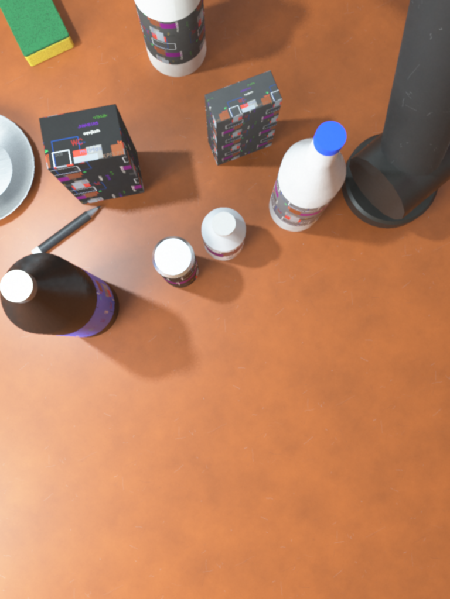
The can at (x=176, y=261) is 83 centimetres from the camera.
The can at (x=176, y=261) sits 83 centimetres from the camera.
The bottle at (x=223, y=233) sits 84.2 centimetres from the camera.
